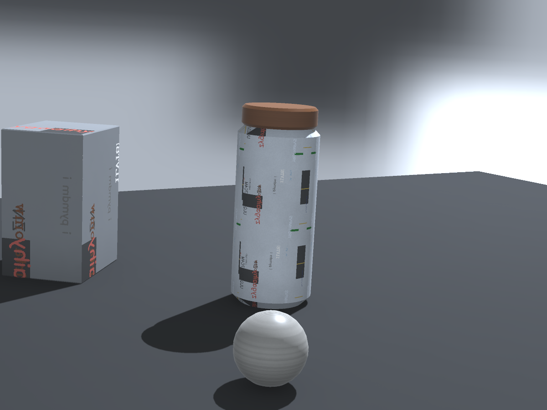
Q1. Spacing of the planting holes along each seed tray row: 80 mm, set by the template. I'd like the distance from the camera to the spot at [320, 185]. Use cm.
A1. 120.5 cm

